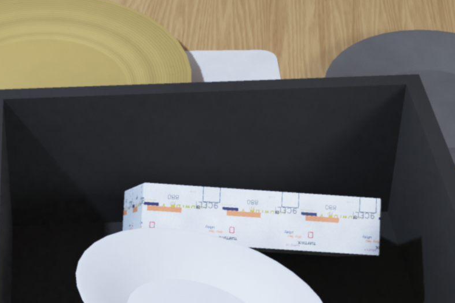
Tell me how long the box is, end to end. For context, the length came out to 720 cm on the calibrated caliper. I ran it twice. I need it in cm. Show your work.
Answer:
720 cm can't be right, so I'll go by the picture.
Distance from the camera ≈ 89.0 cm
Opposite edges: (124, 211), (379, 229)
Apparent span = √((379 - 124)² + (229 - 211)²) = 256 px
Focal length ≈ 1340 px
True span = distance from the camera × apparent span / focal length = 89.0 × 256 / 1340 = 17.0 cm
